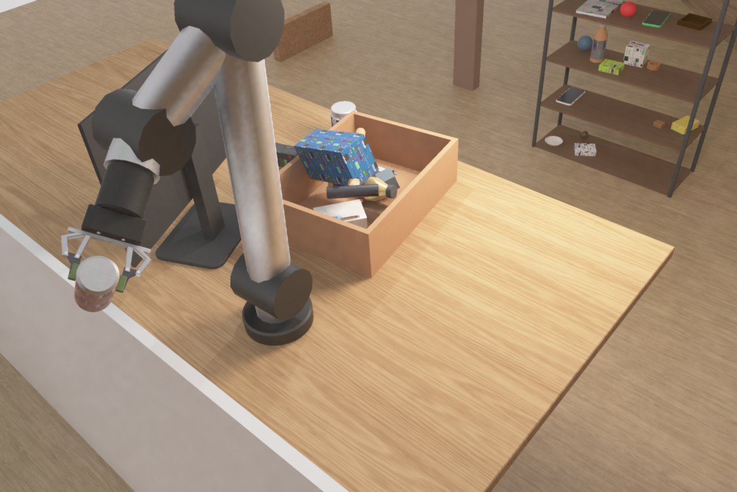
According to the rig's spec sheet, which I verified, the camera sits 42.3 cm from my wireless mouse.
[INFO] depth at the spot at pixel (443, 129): 347.5 cm.
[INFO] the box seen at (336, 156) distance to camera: 143.9 cm.
